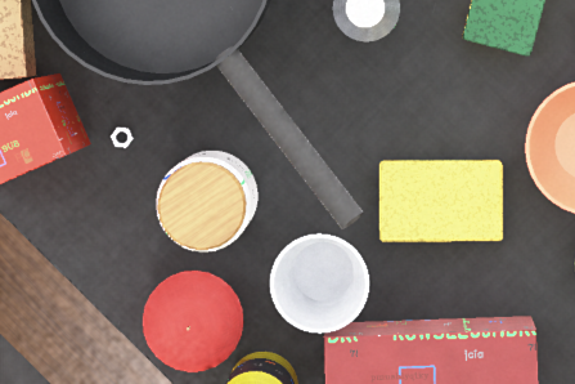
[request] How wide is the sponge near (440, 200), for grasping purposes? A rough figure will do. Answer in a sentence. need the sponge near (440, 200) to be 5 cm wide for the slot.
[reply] The sponge near (440, 200) has a width of 7 cm.
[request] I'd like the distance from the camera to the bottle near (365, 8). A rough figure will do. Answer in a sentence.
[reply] Seen from the camera, the bottle near (365, 8) lies at a depth of 195 cm.
